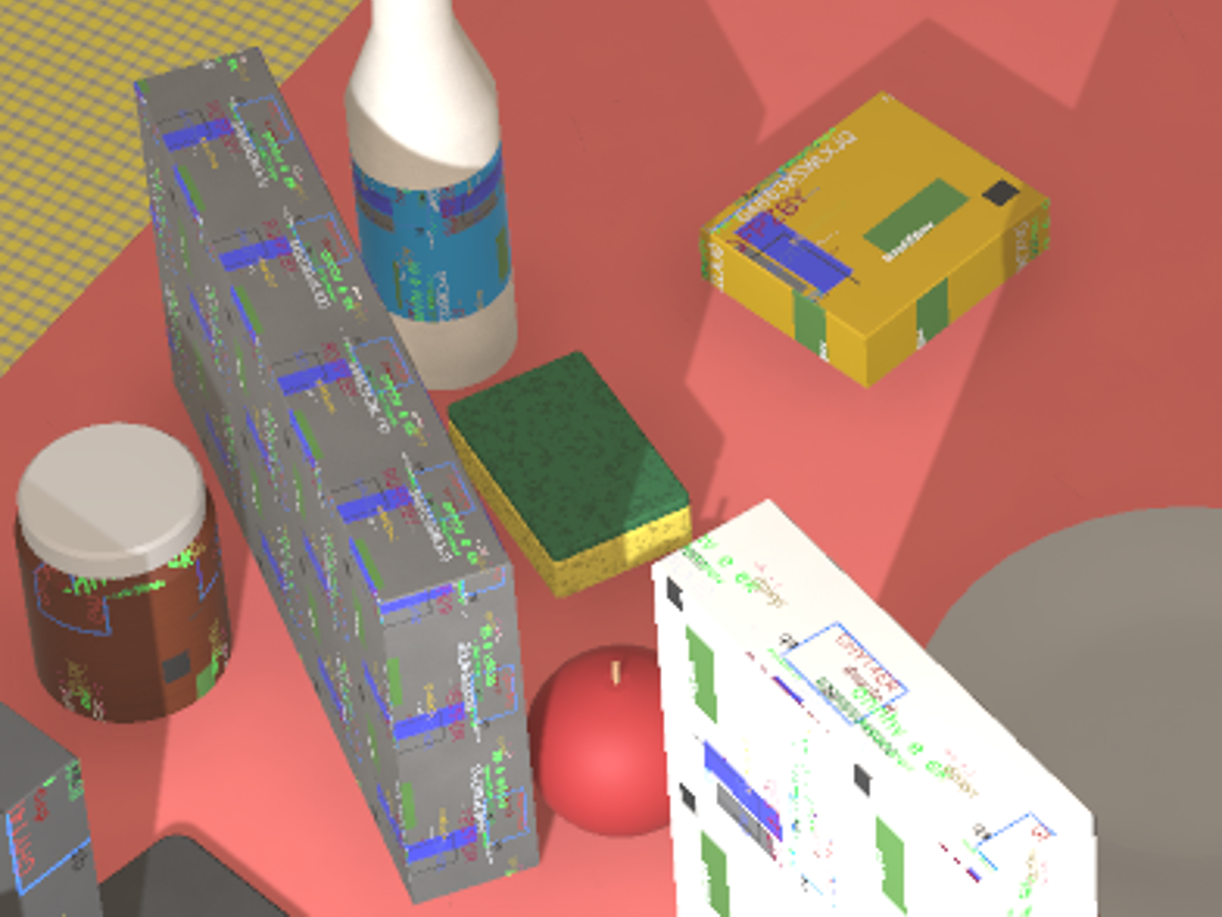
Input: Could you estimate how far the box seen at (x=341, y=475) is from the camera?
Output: about 9.6 feet
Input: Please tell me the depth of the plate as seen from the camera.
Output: about 10 feet
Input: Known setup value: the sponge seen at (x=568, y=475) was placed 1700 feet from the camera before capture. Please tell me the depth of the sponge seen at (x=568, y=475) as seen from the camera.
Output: Roughly 10.2 feet. The 1700 feet figure must have the wrong number or unit.
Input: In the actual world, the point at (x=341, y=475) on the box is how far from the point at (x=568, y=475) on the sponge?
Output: about 0.7 feet
